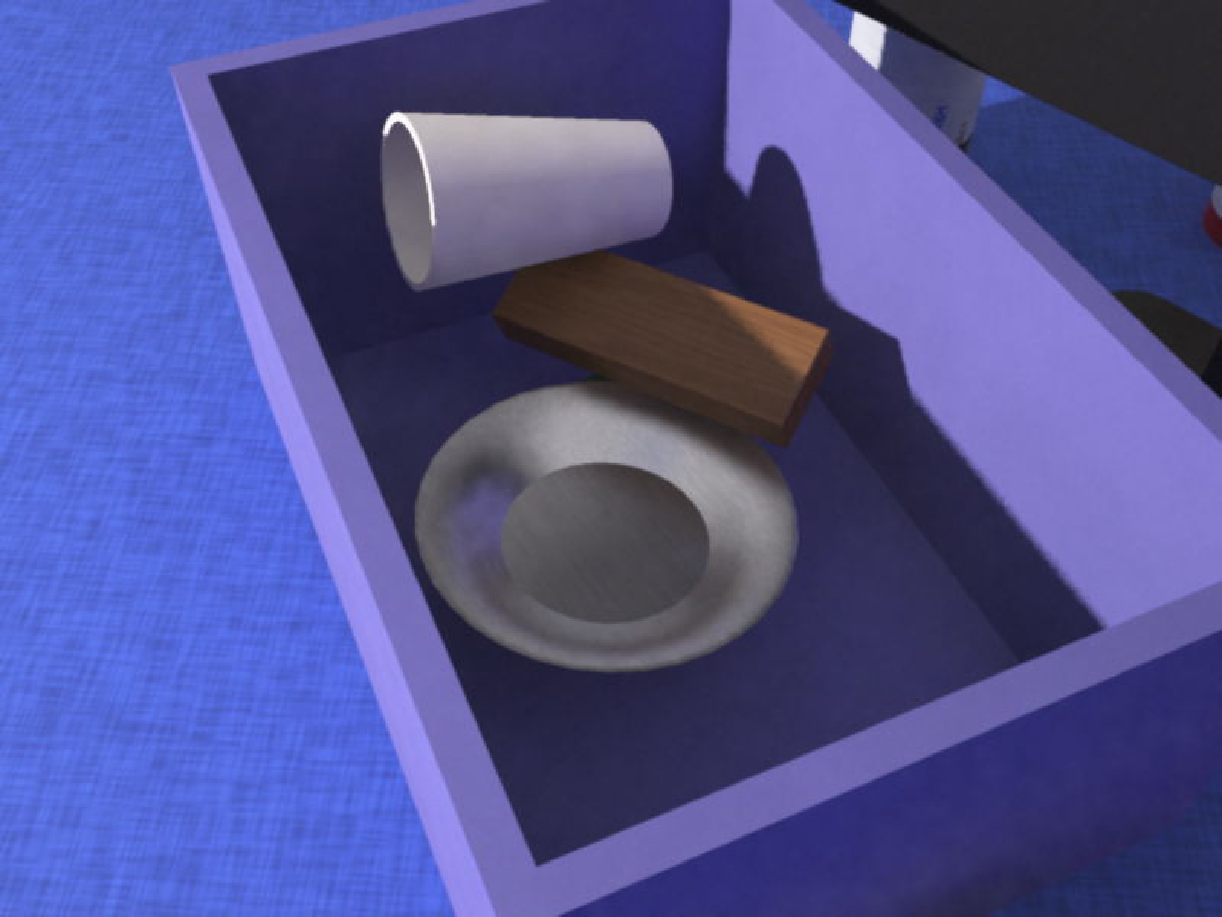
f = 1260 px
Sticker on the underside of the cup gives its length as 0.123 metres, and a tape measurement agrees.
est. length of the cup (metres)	0.123
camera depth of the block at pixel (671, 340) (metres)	0.528
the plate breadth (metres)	0.149
